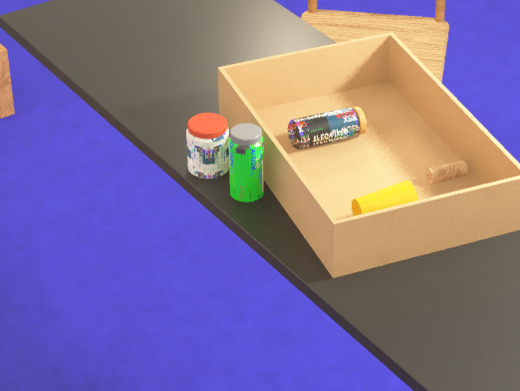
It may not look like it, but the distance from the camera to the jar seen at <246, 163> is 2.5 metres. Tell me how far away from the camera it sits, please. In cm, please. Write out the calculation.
Depth ≈ 250.0 cm, as given
There's nothing to calculate: the depth is 250.0 cm.
